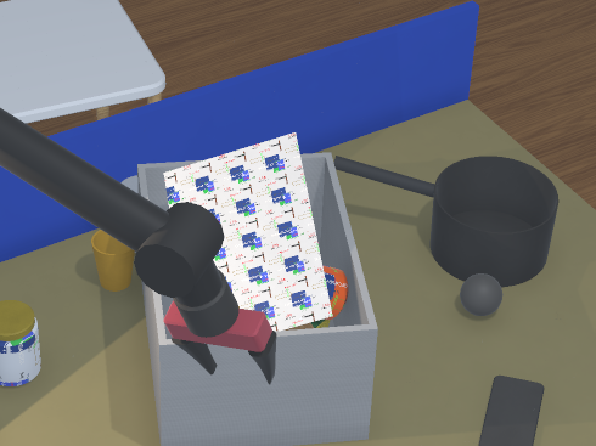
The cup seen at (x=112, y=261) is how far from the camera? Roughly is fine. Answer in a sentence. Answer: The z-distance from the camera to the cup seen at (x=112, y=261) is 266 cm.
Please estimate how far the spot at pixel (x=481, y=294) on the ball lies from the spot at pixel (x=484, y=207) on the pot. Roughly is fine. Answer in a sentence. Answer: The 3D distance between the spot at pixel (x=481, y=294) on the ball and the spot at pixel (x=484, y=207) on the pot comes to 28 cm.
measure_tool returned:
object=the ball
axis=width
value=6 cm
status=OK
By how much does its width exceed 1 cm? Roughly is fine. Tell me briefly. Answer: It works out to 5 cm.
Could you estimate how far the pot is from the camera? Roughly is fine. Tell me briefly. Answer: The depth of the pot is 271 cm.
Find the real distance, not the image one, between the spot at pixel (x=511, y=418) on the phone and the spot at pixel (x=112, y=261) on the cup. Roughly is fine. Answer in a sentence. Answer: The 3D distance between the spot at pixel (x=511, y=418) on the phone and the spot at pixel (x=112, y=261) on the cup comes to 62 cm.
